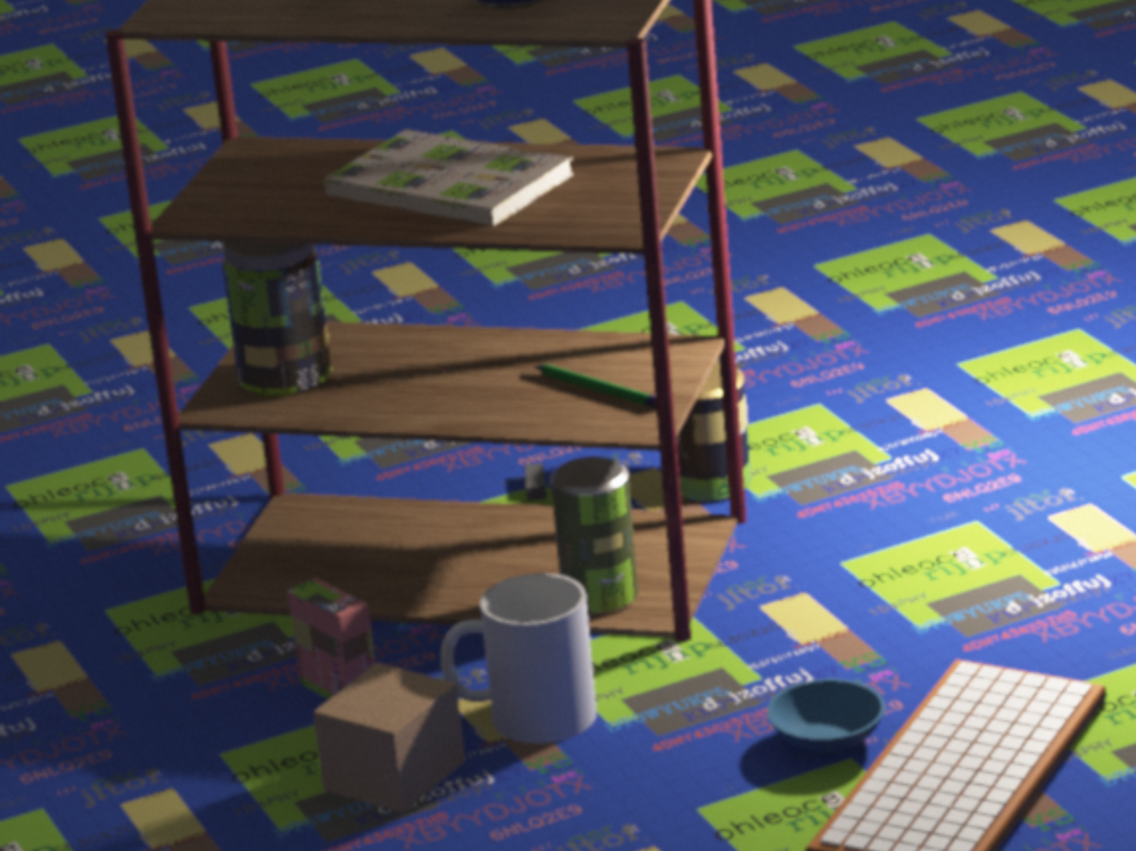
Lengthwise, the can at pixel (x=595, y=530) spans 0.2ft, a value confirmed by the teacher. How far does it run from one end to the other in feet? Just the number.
0.2
